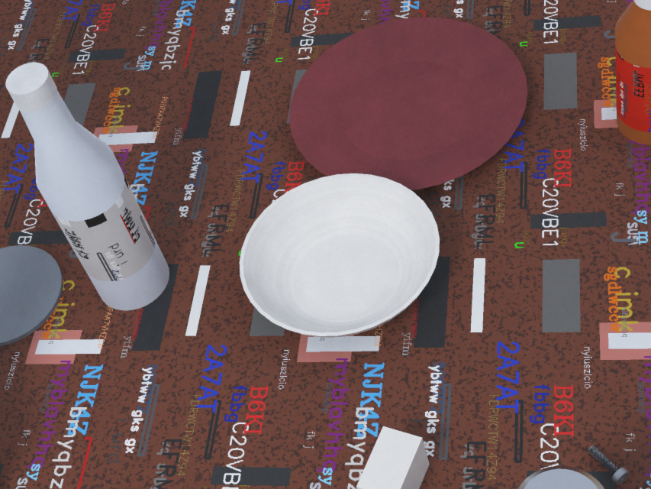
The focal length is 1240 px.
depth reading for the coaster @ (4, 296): 1016 mm
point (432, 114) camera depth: 1049 mm
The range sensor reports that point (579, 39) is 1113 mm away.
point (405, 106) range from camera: 1098 mm
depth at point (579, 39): 1113 mm
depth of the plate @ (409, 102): 1100 mm
